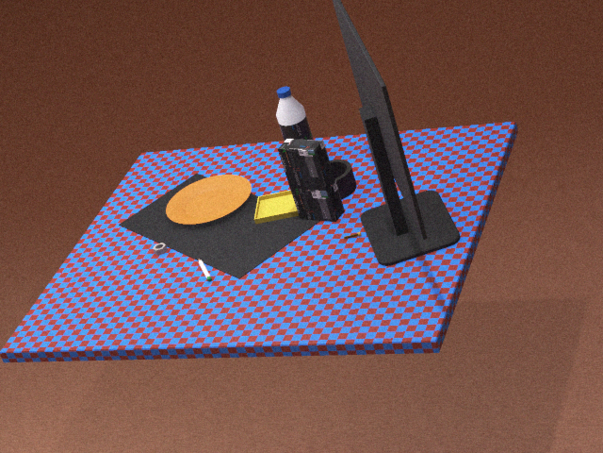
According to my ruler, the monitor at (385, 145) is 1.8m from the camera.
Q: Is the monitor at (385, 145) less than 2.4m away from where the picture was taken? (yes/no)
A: yes
